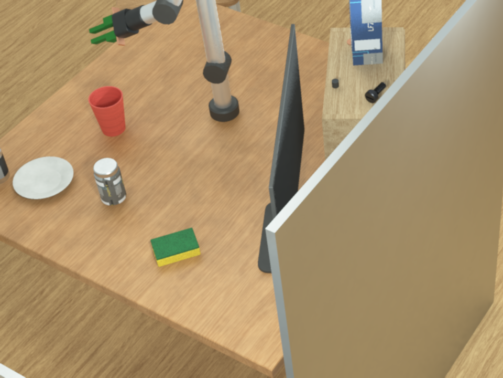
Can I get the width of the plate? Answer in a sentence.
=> In reality, the plate is 0.15 m wide.
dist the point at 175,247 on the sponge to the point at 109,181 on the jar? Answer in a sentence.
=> The direct distance between the point at 175,247 on the sponge and the point at 109,181 on the jar works out to 0.24 m.
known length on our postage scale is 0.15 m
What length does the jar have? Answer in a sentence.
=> The overall length of the jar works out to 0.12 m.
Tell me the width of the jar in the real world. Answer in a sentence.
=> The width across the jar works out to 0.06 m.
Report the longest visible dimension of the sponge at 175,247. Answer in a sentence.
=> Along its longest axis, the sponge at 175,247 measures 0.1 m.
